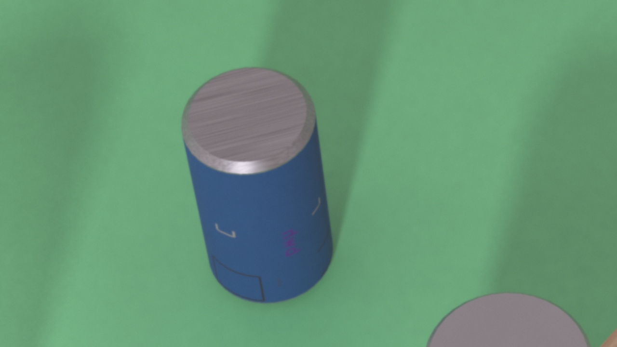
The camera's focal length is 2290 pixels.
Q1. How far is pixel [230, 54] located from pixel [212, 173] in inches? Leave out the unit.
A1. 8

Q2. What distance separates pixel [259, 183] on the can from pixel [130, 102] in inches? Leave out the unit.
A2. 7.8

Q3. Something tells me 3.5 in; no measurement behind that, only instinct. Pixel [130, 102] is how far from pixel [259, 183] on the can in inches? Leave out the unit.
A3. 7.8

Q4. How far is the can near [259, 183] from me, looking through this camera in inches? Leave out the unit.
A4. 43.6

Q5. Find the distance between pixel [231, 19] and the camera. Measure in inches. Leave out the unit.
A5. 51.7

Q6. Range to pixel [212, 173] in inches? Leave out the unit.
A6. 43.6

